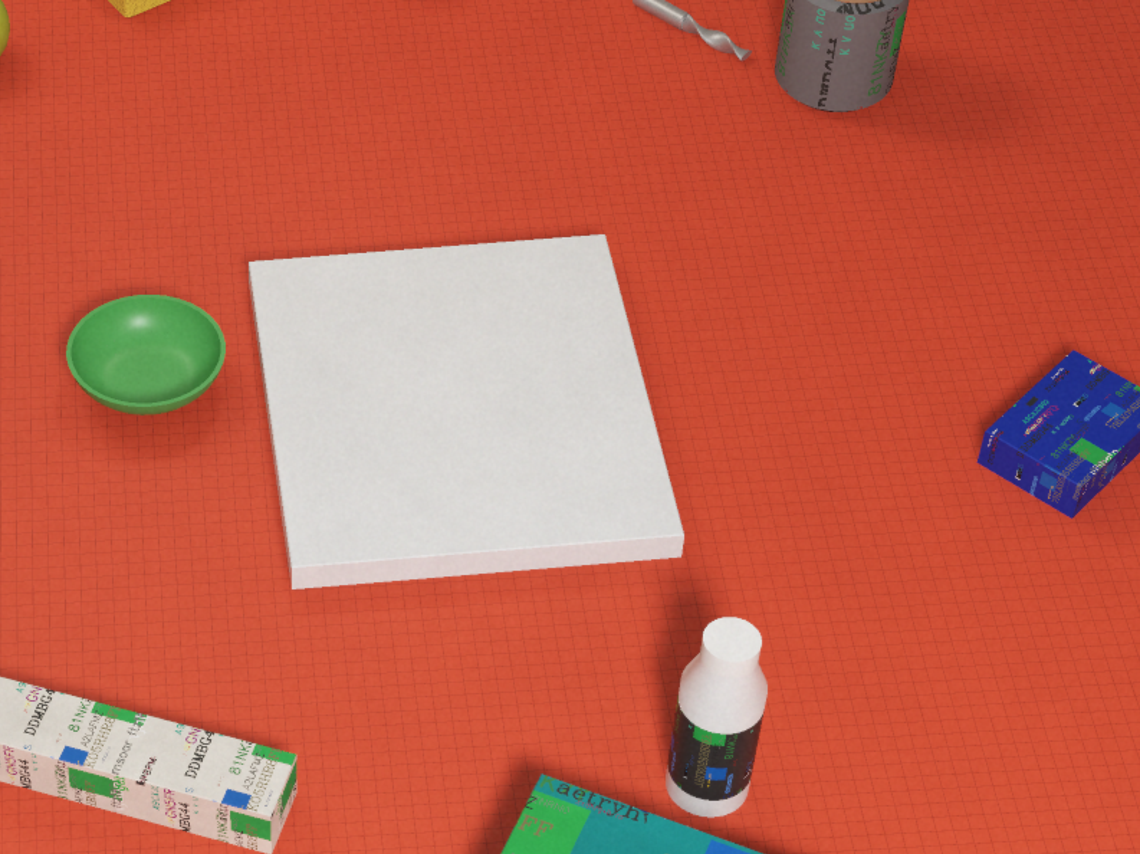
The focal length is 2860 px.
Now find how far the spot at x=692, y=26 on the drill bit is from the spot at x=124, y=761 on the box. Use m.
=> It's about 0.75 m.
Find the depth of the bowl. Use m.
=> Roughly 1.78 m from the viewpoint.
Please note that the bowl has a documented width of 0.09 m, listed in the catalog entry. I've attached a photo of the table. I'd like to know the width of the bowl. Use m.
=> 0.09 m
